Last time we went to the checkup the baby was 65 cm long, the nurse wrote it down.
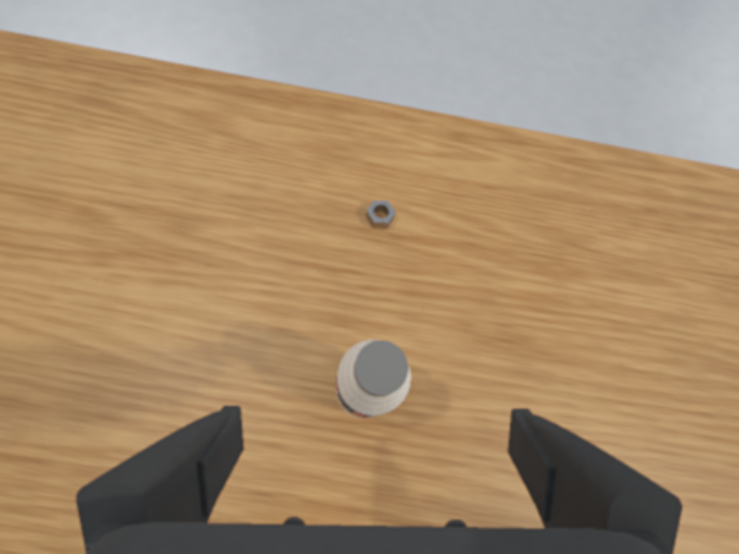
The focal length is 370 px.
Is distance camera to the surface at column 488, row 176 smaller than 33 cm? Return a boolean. false
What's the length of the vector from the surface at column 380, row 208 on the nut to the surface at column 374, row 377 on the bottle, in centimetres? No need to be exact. It comes to 22 cm.
